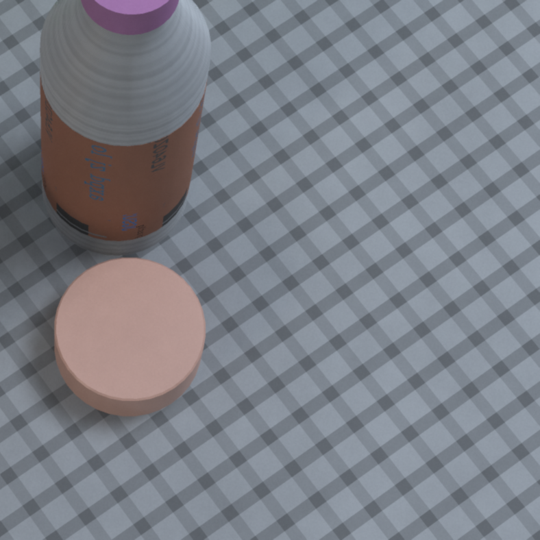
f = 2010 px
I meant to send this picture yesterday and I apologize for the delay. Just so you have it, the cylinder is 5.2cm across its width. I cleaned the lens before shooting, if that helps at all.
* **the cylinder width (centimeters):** 5.2
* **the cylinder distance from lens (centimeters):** 69.2
